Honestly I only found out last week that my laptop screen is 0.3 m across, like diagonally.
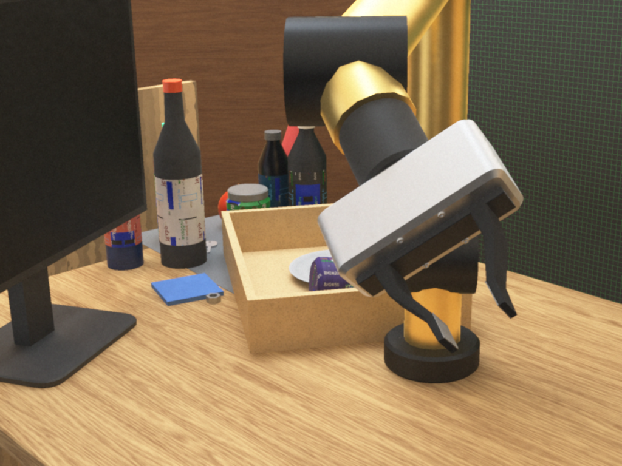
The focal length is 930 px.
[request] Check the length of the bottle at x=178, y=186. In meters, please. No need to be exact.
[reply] Roughly 0.3 m.
